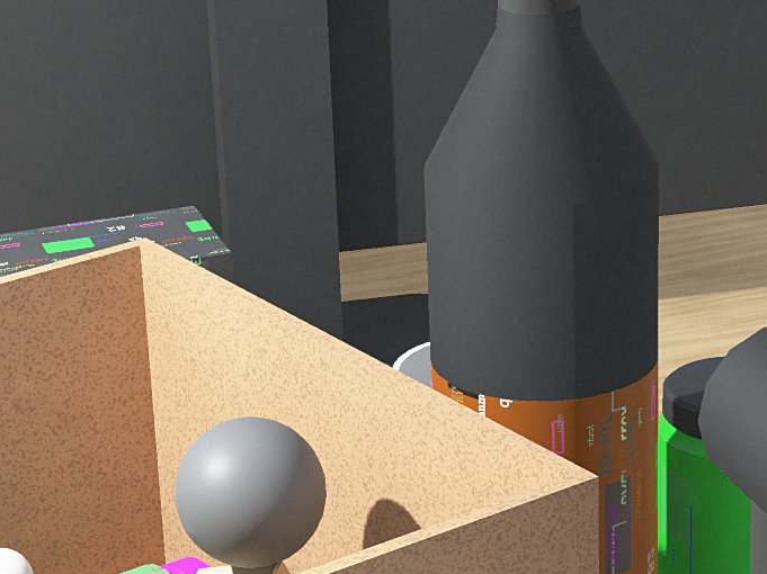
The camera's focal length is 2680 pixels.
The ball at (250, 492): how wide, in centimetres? 5.4
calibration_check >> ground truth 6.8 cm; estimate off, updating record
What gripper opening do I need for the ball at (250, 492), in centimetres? 6.8
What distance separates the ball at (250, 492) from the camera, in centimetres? 120.8
